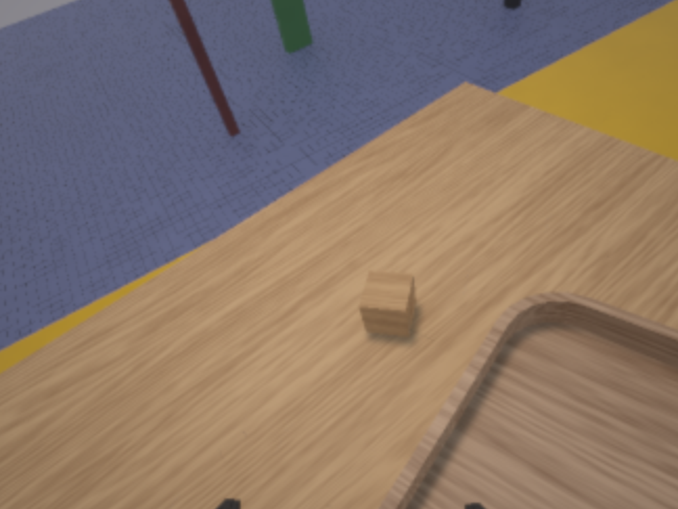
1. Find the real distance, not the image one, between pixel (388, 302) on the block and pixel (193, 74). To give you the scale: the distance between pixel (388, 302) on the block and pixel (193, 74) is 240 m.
240 m can't be right. It looks like about 244.8 cm.
